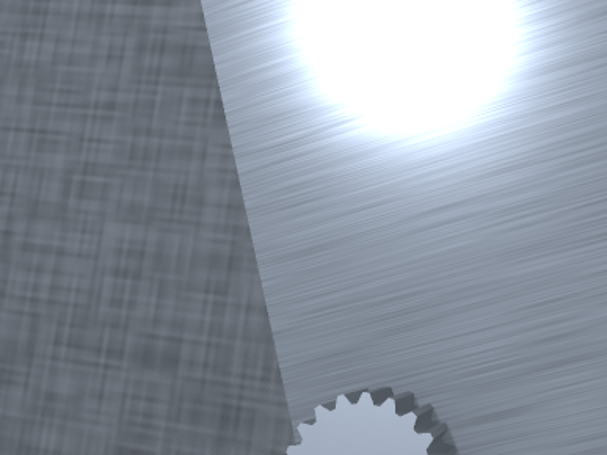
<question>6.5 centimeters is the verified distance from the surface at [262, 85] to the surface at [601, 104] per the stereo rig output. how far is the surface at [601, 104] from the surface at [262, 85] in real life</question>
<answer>The answer is 6.5 centimeters.</answer>
